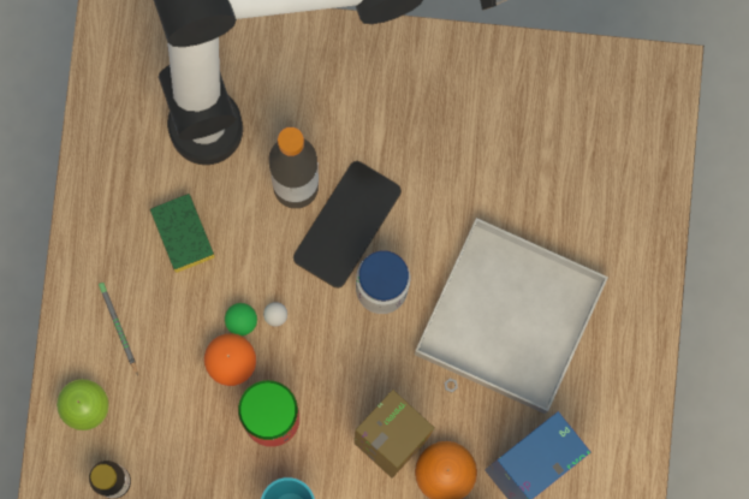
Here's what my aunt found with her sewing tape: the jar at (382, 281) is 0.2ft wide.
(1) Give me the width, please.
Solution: 0.2ft.
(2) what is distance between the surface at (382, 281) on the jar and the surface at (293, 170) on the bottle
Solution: 0.5ft.
